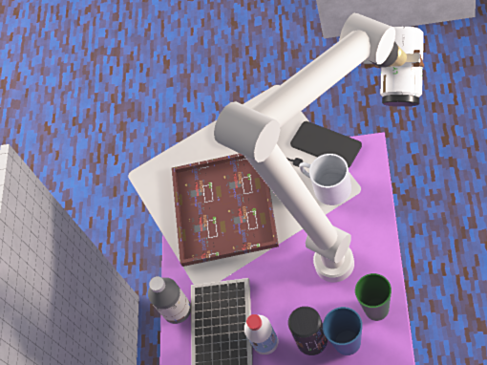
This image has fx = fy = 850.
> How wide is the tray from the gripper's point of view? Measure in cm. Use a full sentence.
The tray has a width of 23 cm.
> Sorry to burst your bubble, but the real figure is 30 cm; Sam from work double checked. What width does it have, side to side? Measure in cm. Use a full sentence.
In reality, the tray is 30 cm wide.
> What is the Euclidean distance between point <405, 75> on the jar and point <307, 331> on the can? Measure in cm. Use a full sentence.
Going straight from point <405, 75> on the jar to point <307, 331> on the can covers 71 cm.
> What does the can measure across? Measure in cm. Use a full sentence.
The span of the can from edge to edge is 8 cm.
